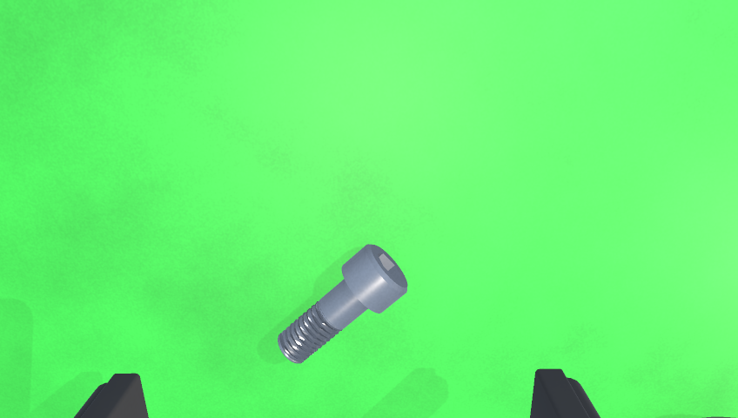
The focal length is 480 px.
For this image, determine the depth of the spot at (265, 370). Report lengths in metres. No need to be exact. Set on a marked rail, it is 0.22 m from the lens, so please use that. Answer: That's 0.22 m.
